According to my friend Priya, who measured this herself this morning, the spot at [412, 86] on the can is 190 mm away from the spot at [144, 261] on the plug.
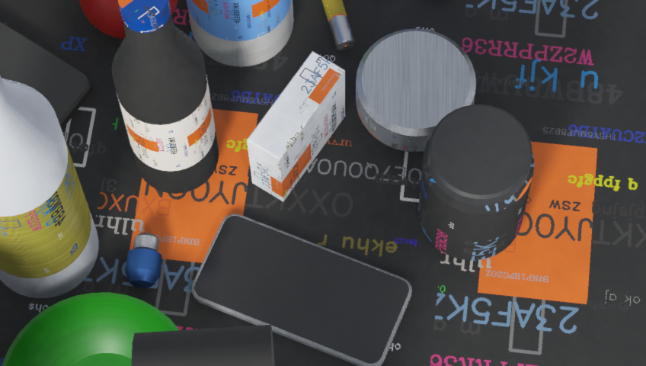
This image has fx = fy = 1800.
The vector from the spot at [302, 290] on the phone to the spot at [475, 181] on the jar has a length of 133 mm.
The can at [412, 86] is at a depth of 1075 mm.
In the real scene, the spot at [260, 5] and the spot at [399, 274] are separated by 177 mm, point to point.
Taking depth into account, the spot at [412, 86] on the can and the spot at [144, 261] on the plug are 190 mm apart.
